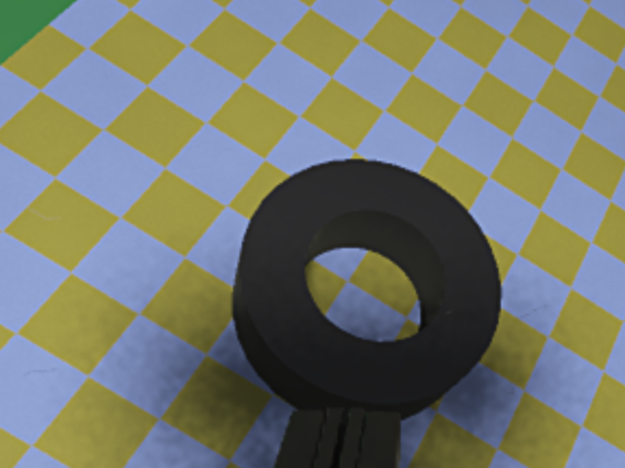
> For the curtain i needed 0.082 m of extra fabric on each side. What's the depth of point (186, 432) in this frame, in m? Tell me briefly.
0.162 m or so.
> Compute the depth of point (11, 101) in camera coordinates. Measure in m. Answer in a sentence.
It's roughly 0.193 m from the lens.
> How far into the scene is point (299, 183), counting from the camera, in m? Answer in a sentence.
It's about 0.174 m away.
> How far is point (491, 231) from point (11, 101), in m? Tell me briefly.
roughly 0.121 m
